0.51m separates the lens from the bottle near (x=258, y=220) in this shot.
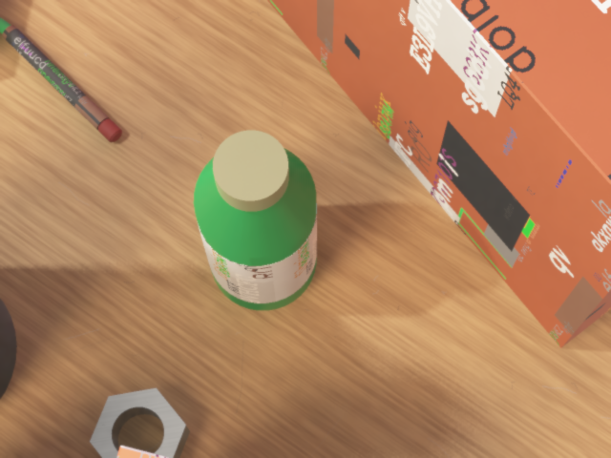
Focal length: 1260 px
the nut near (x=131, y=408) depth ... 0.578m.
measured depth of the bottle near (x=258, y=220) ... 0.51m.
